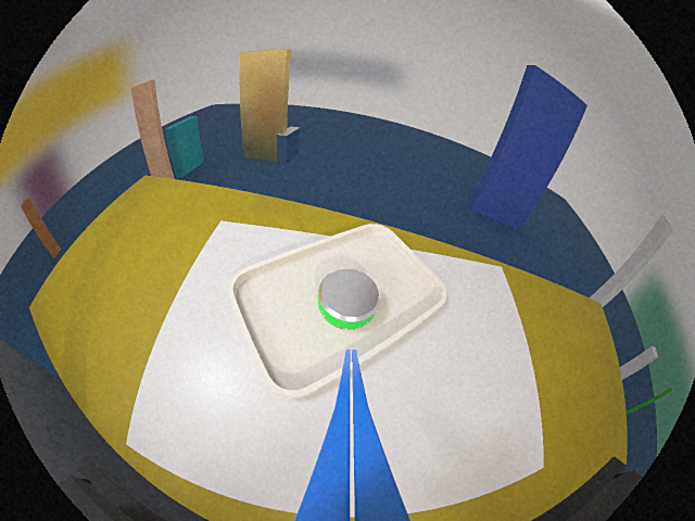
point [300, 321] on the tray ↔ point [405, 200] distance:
1725 mm
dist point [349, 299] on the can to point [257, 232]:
225 mm
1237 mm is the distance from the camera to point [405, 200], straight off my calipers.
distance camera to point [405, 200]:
1237 mm
